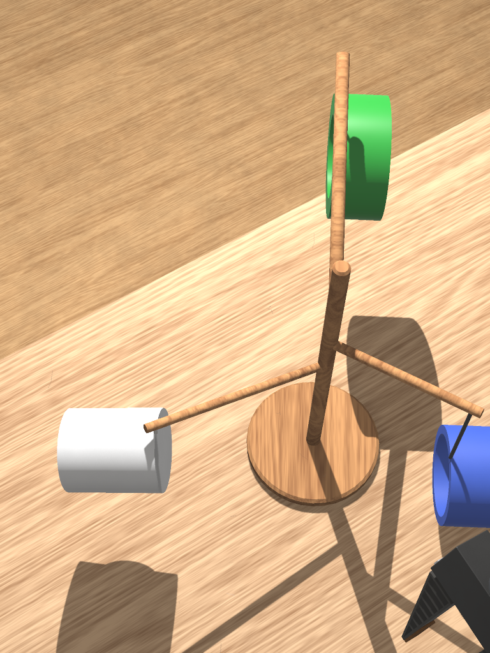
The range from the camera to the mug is 838 millimetres.
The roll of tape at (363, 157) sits 878 millimetres from the camera.
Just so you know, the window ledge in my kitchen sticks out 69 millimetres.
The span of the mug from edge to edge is 70 millimetres.
